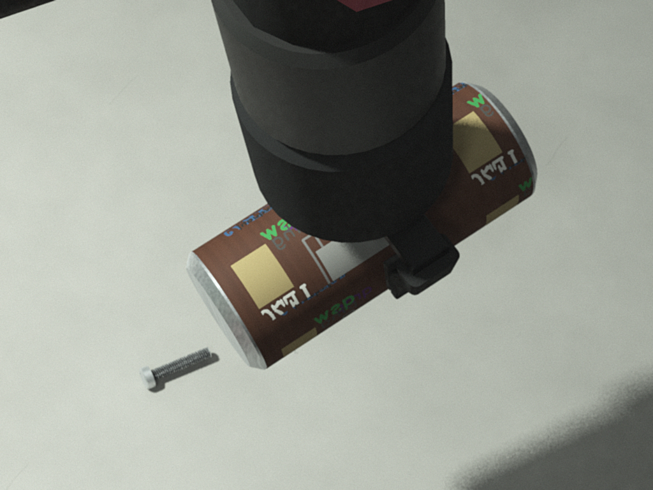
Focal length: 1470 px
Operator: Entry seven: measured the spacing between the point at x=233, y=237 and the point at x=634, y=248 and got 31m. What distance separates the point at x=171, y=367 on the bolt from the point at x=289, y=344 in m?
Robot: ~0.204m
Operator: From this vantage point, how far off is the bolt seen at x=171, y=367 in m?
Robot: I'd say 0.743m.
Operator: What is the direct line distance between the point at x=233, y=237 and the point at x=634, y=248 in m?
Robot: That 31m doesn't fit this picture. I'd estimate 0.332m.
